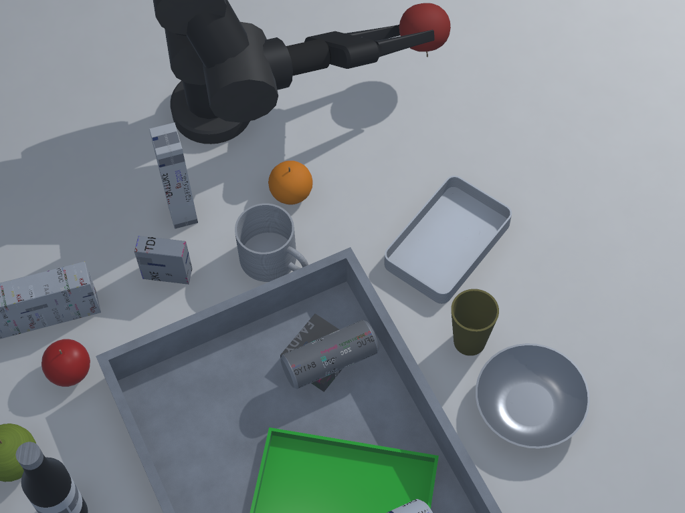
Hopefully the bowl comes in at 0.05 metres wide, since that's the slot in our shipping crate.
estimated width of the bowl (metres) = 0.16
